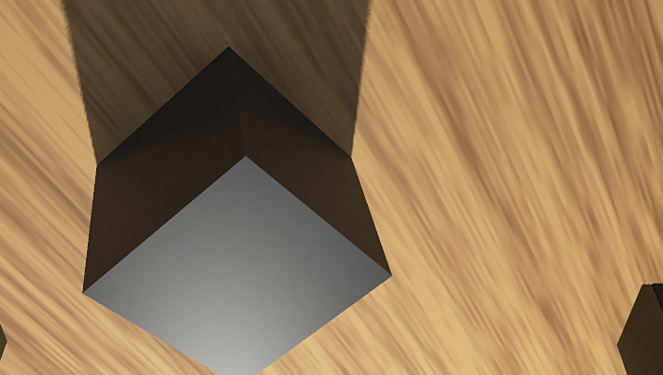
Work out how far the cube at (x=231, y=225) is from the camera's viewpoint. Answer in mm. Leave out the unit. 155
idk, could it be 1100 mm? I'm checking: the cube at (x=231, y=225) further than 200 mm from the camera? no
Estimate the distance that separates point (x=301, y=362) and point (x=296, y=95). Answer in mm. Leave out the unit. 96
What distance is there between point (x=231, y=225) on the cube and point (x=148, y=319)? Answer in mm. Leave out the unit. 30
